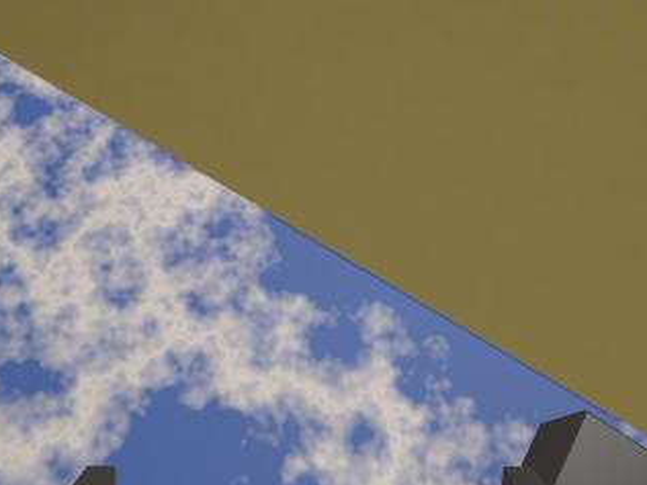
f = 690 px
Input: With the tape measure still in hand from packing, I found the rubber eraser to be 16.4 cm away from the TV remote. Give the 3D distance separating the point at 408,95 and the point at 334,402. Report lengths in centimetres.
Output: In the real scene, the point at 408,95 and the point at 334,402 are separated by 90 cm, point to point.
